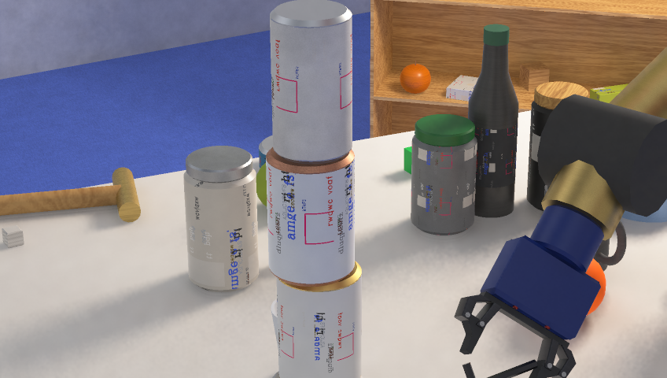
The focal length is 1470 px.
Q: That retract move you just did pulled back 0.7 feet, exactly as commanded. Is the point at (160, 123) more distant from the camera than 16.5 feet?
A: no
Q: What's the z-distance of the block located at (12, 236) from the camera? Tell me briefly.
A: Looks like 5.6 feet.
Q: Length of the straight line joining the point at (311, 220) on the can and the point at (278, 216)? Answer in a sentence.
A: I get 0.1 feet.
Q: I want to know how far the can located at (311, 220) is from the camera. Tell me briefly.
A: 4 feet or so.
